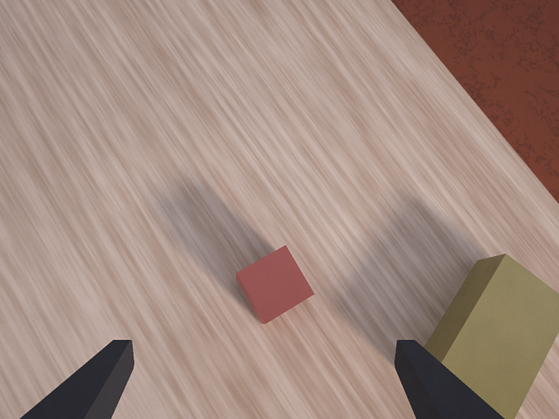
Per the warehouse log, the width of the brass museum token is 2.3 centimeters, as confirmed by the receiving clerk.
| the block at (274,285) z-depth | 21.5 centimeters |
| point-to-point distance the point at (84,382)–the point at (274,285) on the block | 12.1 centimeters |
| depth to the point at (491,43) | 144.6 centimeters |
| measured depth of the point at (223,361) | 23.1 centimeters |
